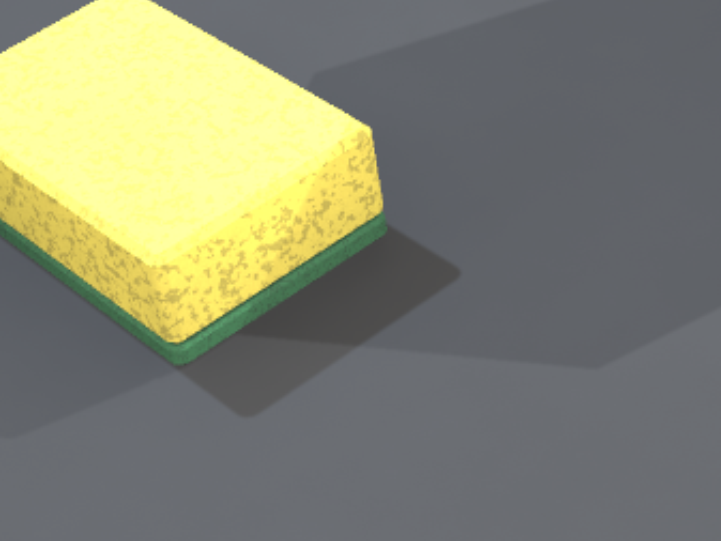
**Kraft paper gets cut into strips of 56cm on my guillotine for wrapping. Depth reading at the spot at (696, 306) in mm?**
545 millimetres

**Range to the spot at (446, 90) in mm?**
623 millimetres

